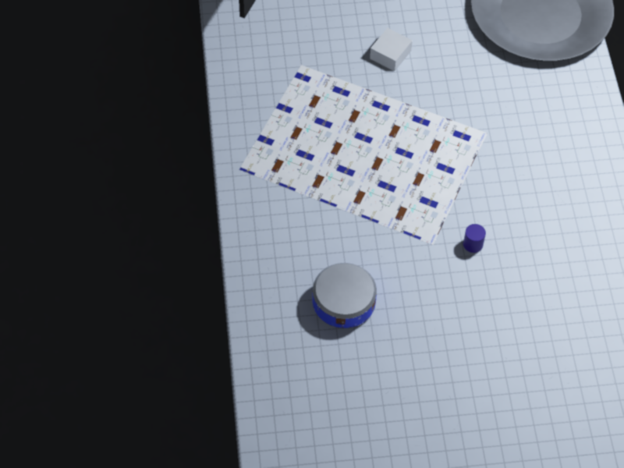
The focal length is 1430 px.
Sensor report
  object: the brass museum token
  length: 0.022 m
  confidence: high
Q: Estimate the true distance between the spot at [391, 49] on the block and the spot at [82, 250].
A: 1.1 m
